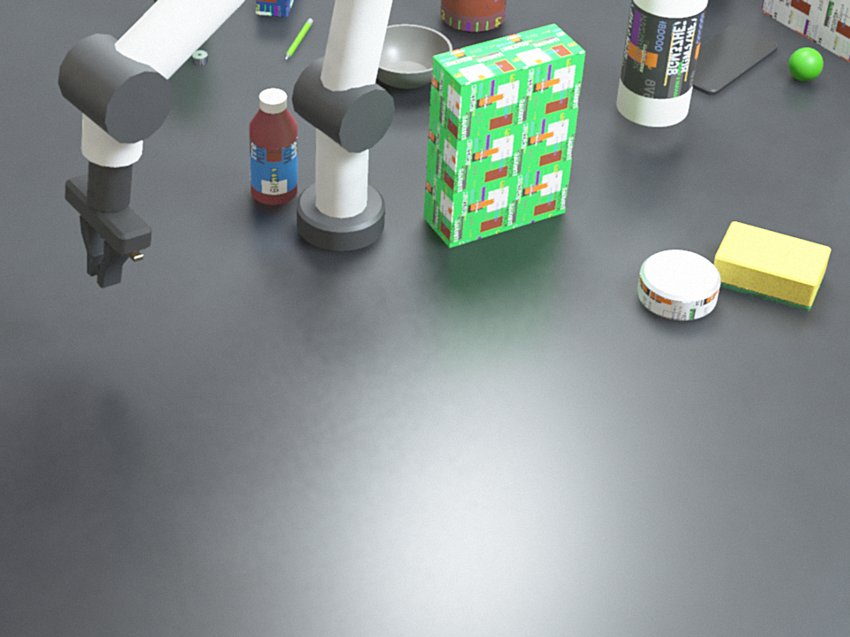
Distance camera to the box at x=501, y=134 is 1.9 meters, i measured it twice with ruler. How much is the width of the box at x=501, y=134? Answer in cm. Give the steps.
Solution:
Depth ≈ 190.0 cm (as stated)
Edge pixels: (428, 131), (573, 140)
Size in pixels = √((573 - 428)² + (140 - 131)²) = 145 px
Focal length ≈ 1750 px
Actual size = depth × size in pixels / focal length = 190.0 × 145 / 1750 = 15.7 cm
